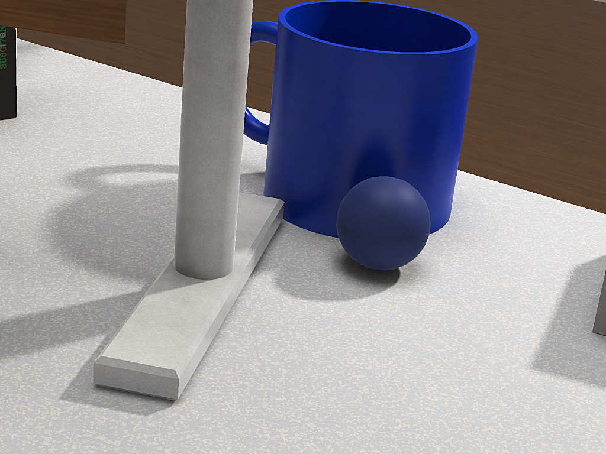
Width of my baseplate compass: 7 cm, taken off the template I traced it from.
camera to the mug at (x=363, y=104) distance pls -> 50 cm
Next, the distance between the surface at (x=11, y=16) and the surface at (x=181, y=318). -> 12 cm
